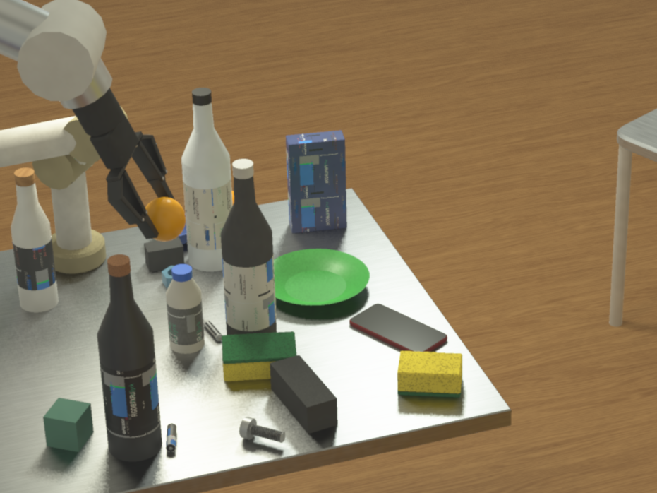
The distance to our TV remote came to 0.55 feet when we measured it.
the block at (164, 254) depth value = 10.3 feet
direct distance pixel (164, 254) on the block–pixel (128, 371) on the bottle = 1.7 feet
